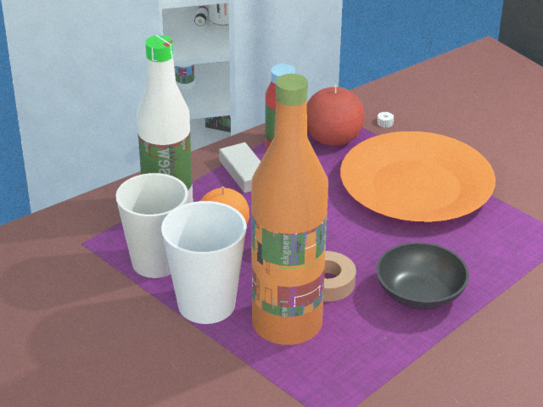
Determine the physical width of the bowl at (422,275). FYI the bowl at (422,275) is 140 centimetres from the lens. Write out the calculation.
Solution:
Depth ≈ 140.0 cm (your figure)
Endpoints: (377, 275), (468, 275)
Apparent size = 468 - 377 = 91 px
Focal length ≈ 1230 px
True size = depth × apparent size / focal length = 140.0 × 91 / 1230 = 10.4 cm
